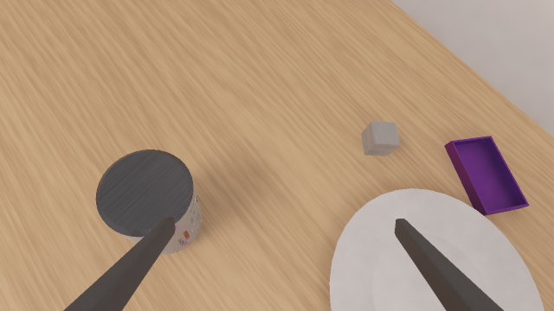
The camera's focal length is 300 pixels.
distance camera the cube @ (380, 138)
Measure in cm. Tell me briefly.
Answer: 38.9 cm or so.
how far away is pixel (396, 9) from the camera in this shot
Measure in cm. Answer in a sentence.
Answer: It's roughly 56.2 cm from the lens.
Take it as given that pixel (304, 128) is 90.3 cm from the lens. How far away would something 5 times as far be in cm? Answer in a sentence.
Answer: That comes to 451.5 cm.
